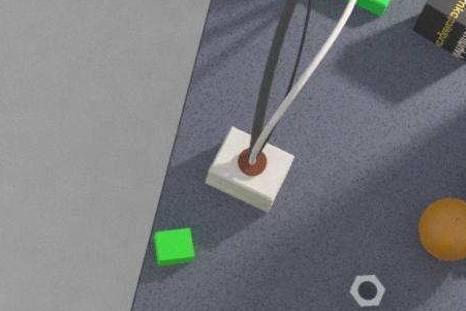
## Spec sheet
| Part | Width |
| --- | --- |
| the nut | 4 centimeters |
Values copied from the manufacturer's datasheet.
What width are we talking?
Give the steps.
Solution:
Actual size = 4.0 cm (as stated)
There's nothing to calculate: the width is 4.0 cm.
